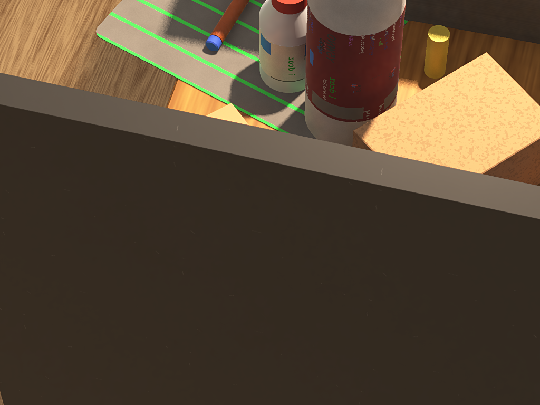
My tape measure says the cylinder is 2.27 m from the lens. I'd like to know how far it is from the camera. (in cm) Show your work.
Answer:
Distance ≈ 227.0 cm (given)
Answer: 227.0 cm
